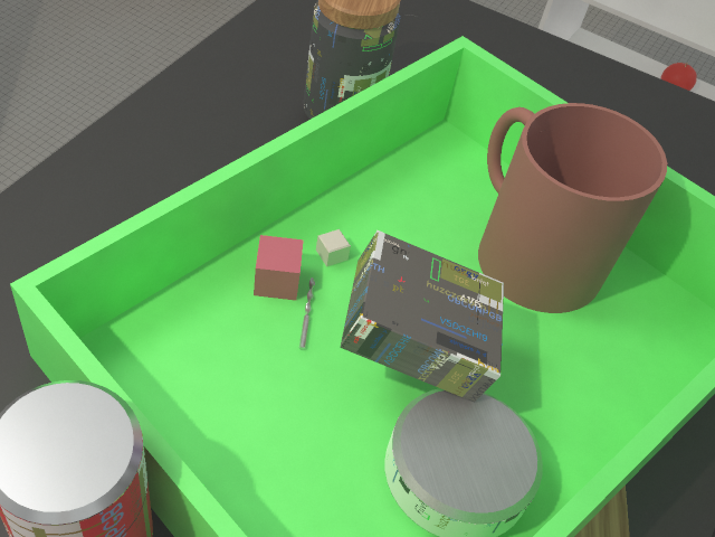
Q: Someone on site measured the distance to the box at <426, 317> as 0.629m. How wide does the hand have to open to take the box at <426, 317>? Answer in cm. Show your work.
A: Distance from the camera ≈ 62.9 cm (as stated)
Opposite edges: (353, 286), (500, 346)
Span in the image = √((500 - 353)² + (346 - 286)²) = 159 px
Focal length ≈ 850 px
Real span = distance from the camera × span in the image / focal length = 62.9 × 159 / 850 = 11.8 cm
